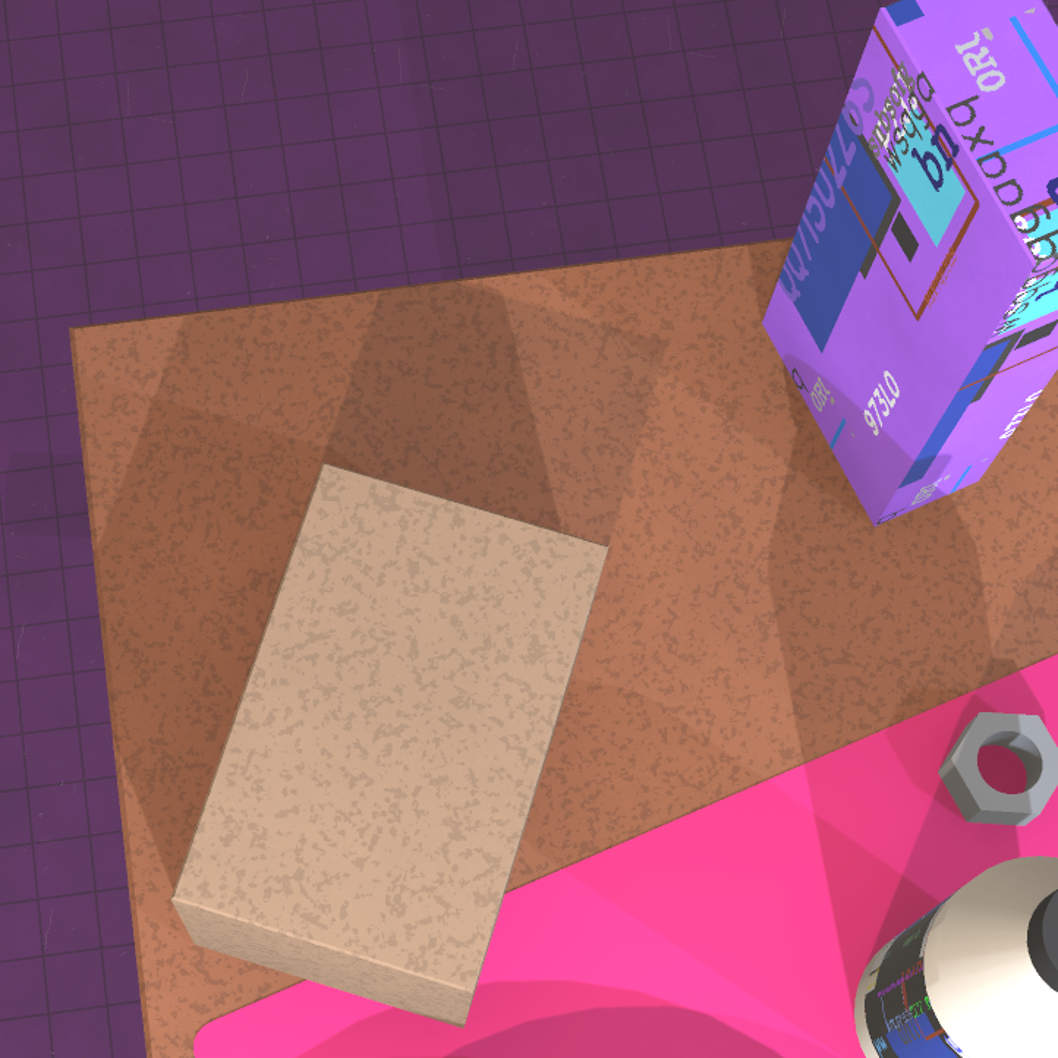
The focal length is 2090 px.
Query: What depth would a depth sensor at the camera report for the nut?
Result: Approx. 26.3 in.
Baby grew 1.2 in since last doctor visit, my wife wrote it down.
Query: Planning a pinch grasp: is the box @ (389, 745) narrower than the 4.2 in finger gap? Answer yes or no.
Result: Yes.
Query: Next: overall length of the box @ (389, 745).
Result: Approx. 5.9 in.
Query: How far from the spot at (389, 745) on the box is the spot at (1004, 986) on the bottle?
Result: Approx. 7.1 in.
